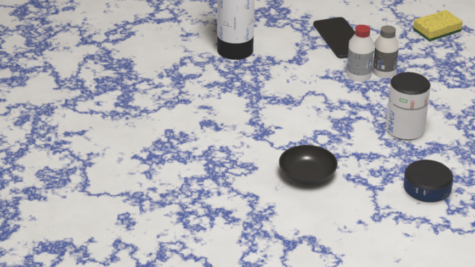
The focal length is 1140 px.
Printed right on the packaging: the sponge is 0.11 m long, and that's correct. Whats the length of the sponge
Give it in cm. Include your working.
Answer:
True size ≈ 11.0 cm (from the question)
Answer: 11.0 cm
